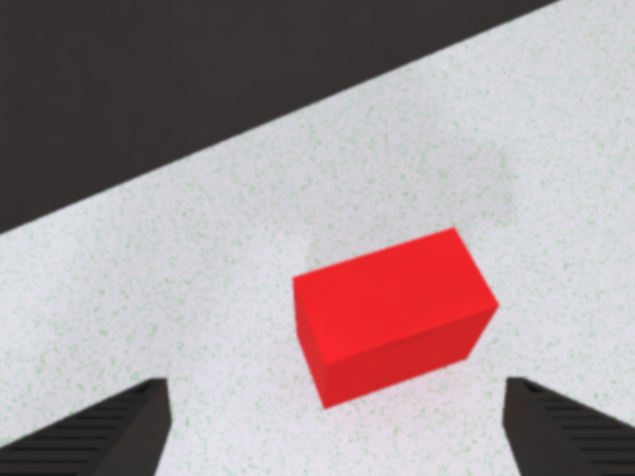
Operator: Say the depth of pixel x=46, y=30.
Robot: 156.3 cm.
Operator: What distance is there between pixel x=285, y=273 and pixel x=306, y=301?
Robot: 8.5 cm.
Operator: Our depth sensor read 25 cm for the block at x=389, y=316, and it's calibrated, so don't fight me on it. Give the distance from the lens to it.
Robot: 25 cm.
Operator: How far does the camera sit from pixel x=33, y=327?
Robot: 31.7 cm.
